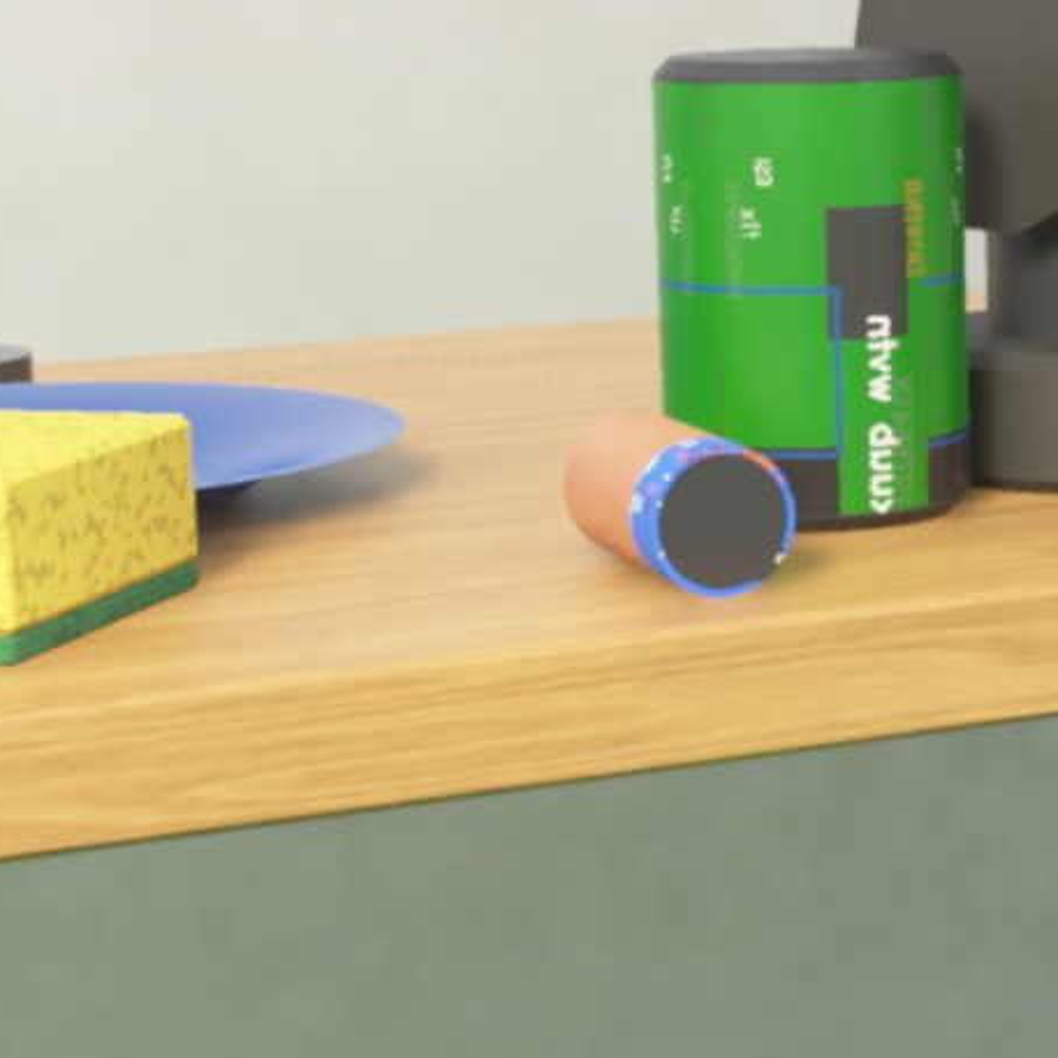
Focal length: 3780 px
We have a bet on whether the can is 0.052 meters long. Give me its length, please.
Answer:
0.111 meters
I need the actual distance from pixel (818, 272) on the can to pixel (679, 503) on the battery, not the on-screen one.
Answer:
0.091 meters
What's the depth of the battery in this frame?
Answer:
0.804 meters
